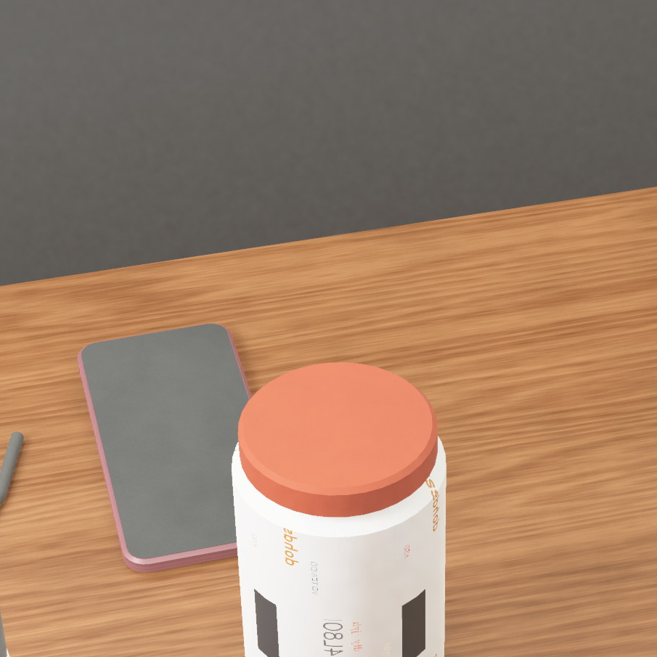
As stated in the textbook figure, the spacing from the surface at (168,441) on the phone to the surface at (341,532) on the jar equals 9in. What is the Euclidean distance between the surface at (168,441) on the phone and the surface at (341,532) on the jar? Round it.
9in
